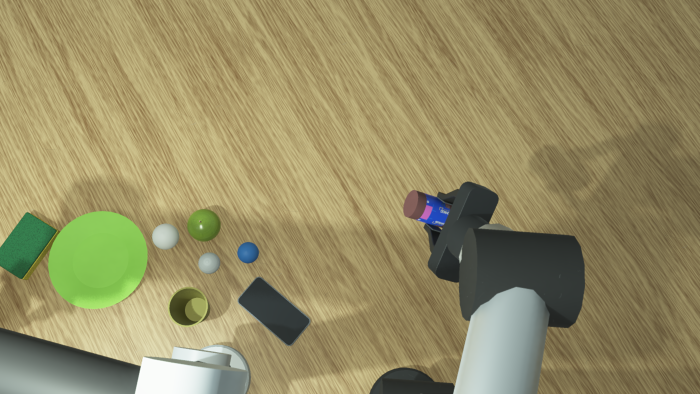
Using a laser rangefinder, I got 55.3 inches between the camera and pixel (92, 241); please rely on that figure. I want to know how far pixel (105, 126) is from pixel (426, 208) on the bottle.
As the crow flies, pixel (426, 208) on the bottle to pixel (105, 126) is 33.6 inches.
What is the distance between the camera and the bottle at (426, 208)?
The depth at the bottle at (426, 208) is 40.1 inches.
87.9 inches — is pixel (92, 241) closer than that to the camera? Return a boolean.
True
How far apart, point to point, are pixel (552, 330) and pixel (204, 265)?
The straight-line distance between pixel (552, 330) and pixel (204, 265) is 30.4 inches.
